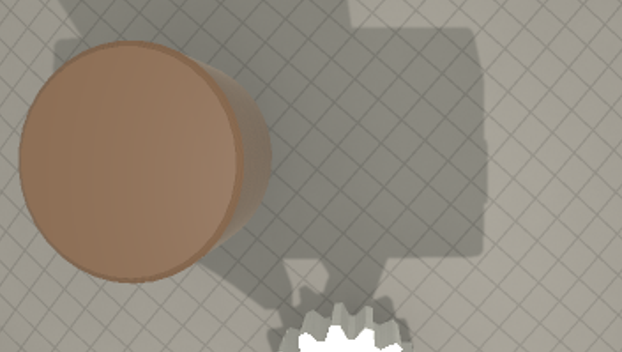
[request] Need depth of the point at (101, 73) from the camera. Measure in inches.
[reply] 5.8 inches
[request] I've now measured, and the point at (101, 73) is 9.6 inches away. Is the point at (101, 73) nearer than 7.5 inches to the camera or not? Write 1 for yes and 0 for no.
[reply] 0
